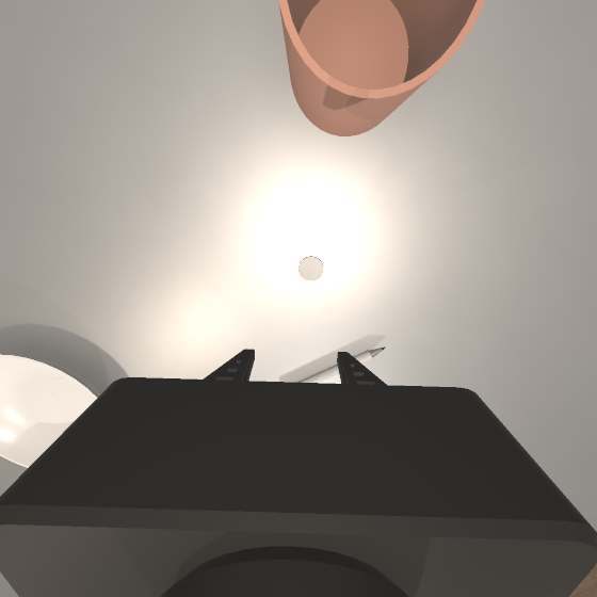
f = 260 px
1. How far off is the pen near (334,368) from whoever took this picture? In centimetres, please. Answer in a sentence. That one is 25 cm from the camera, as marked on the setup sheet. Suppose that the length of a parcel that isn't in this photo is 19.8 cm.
The depth is 25 cm.
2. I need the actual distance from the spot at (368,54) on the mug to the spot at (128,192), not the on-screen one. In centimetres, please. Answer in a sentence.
I get 19.1 cm.
